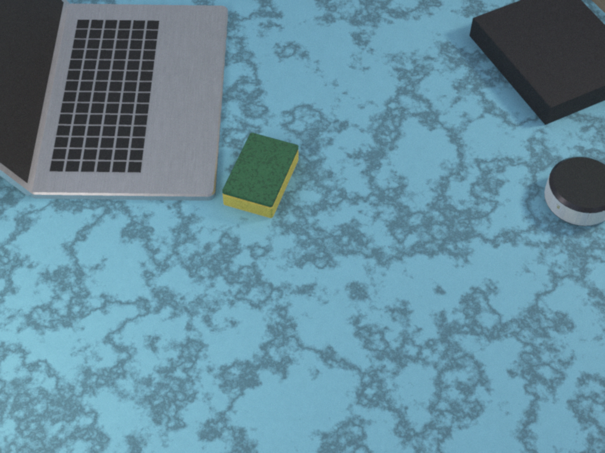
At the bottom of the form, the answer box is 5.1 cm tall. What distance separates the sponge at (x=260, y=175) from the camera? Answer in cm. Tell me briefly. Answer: The sponge at (x=260, y=175) is at a depth of 125.4 cm.
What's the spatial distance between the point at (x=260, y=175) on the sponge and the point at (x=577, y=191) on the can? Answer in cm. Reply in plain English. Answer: Straight-line distance, the point at (x=260, y=175) on the sponge to the point at (x=577, y=191) on the can: 37.6 cm.
